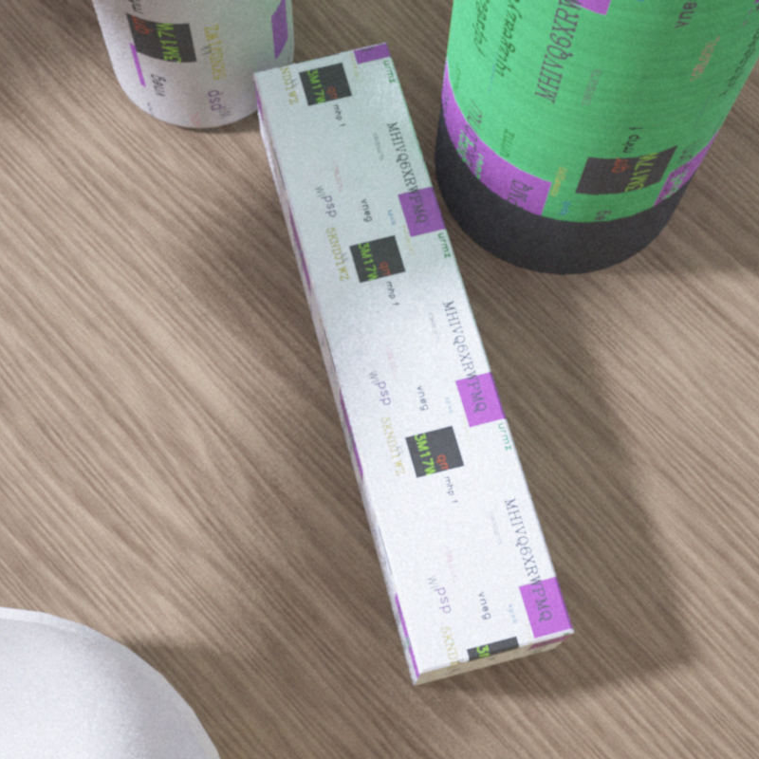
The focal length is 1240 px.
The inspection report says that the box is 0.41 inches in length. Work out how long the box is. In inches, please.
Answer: About 8 inches, going by the photo. Is 0.41 inches a typo?
